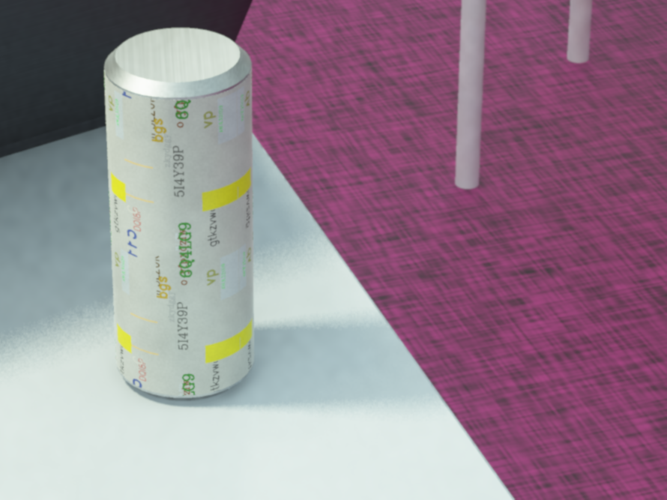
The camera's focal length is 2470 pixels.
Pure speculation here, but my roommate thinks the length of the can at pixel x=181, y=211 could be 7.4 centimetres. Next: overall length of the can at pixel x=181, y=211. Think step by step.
Distance from the camera ≈ 91.4 cm
Edges: (177, 28), (181, 400)
Size in the image = √((181 - 177)² + (400 - 28)²) = 372 px
True size = distance from the camera × size in the image / focal length = 91.4 × 372 / 2470 = 13.8 cm
